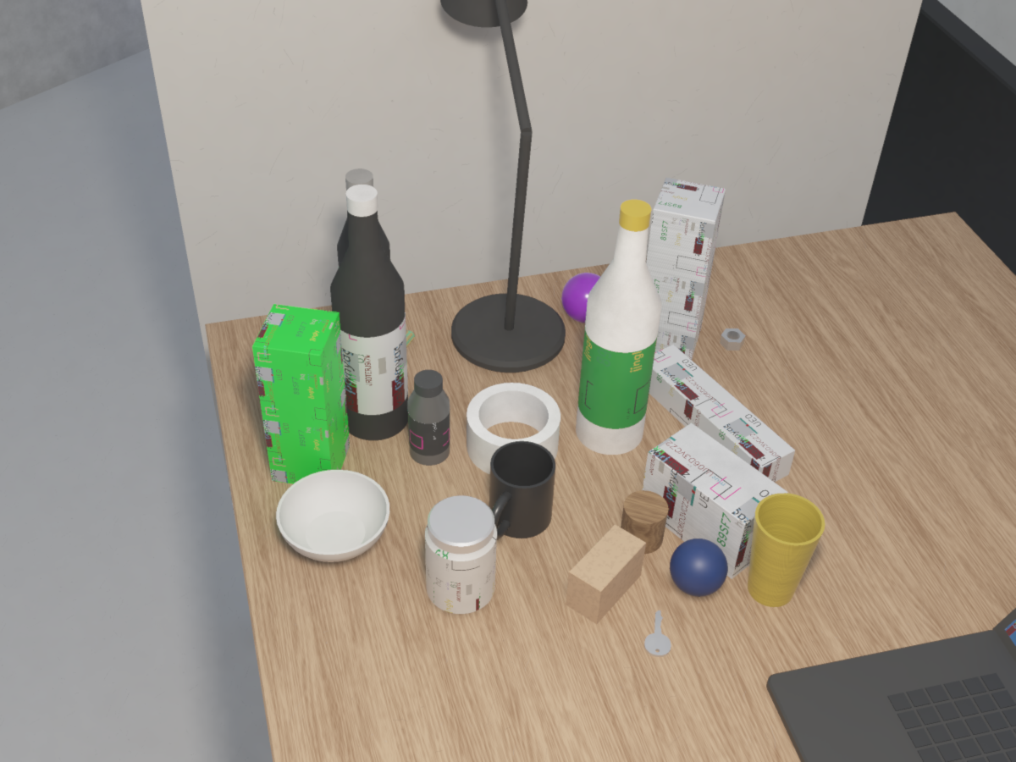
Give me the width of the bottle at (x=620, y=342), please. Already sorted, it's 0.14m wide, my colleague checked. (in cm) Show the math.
Physical size ≈ 14.0 cm (given)
So the width is 14.0 cm.
